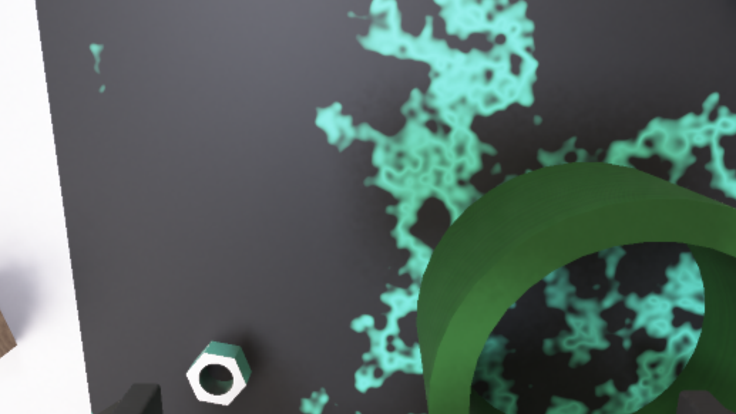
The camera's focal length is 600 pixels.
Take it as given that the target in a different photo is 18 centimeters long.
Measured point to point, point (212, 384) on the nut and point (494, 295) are 10.1 centimeters apart.
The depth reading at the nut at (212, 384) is 18.5 centimeters.
